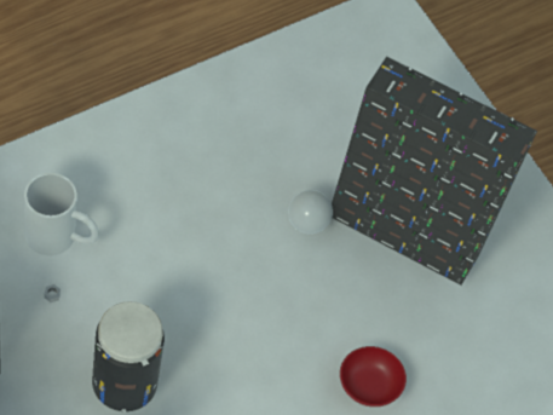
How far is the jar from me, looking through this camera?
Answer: Depth: 202 cm.
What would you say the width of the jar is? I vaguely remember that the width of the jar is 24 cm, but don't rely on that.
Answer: The jar: about 8 cm.
